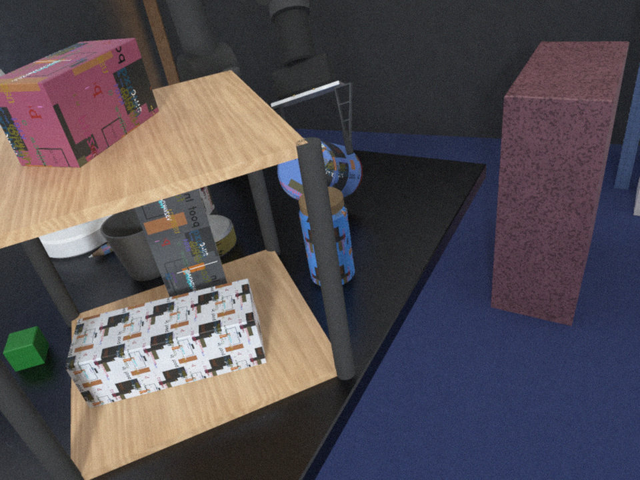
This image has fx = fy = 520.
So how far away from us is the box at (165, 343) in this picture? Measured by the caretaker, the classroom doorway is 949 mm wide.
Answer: The box at (165, 343) sits about 544 mm away.
